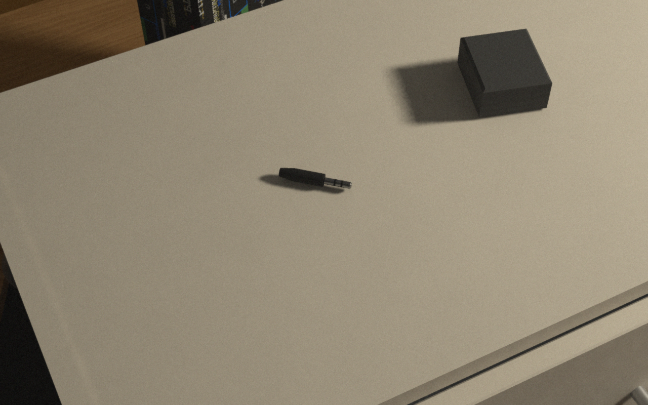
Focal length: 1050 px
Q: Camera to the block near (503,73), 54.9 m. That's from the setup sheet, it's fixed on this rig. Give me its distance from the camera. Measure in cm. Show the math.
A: 54.9 m can't be right, so I'll go by the picture.
Physical size ≈ 4.2 cm
Endpoints: (463, 78), (544, 66)
Size in pixels = √((544 − 463)² + (78 − 66)²) = 82 px
Depth = focal length × physical size ÷ size in pixels = 1050 × 4.2 ÷ 82 = 53.8 cm
